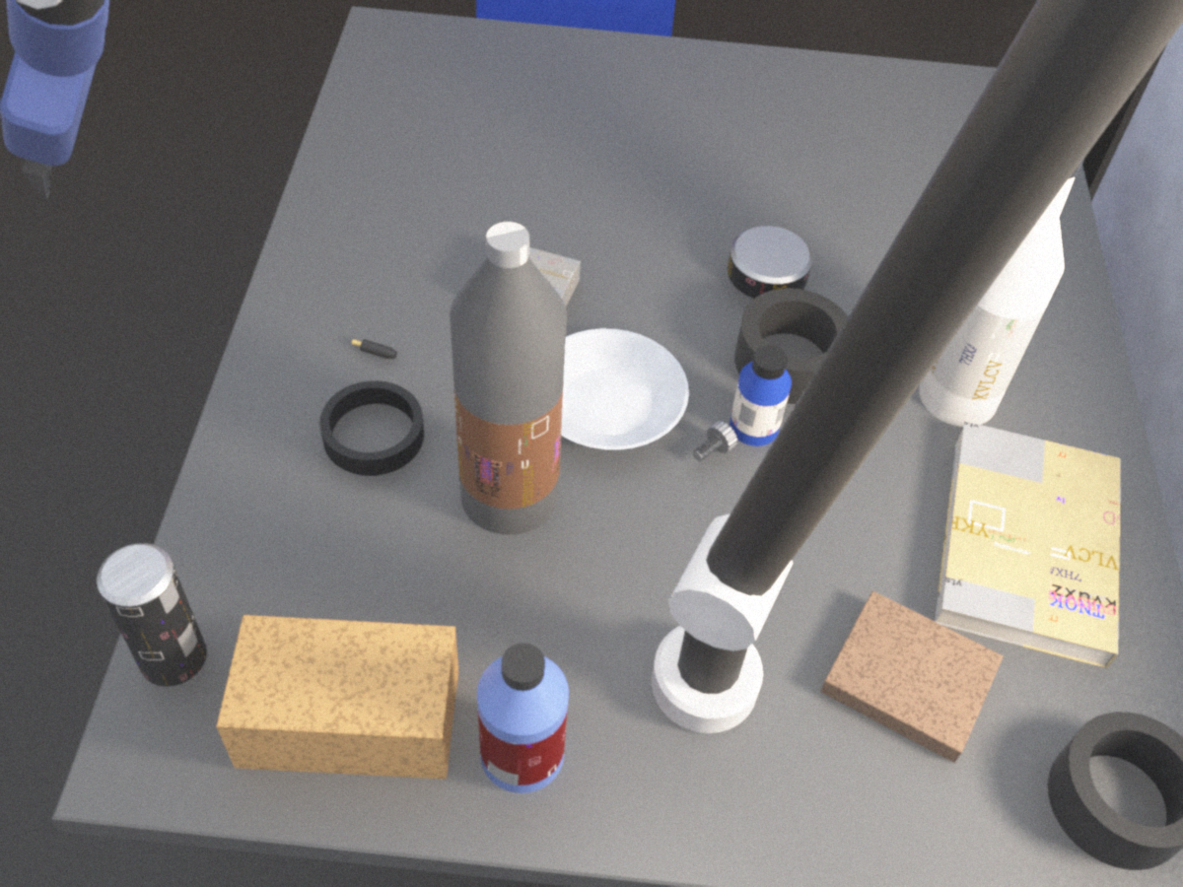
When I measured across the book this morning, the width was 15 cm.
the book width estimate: 15 cm.
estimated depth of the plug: 120 cm.
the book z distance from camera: 108 cm.
